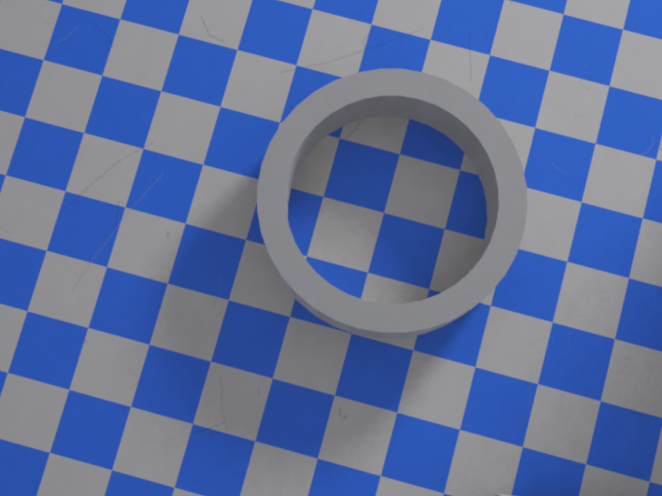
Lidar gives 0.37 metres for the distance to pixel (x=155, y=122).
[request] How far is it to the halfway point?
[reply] 0.185 metres.
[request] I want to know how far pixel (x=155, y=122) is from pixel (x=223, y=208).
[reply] 0.043 metres.
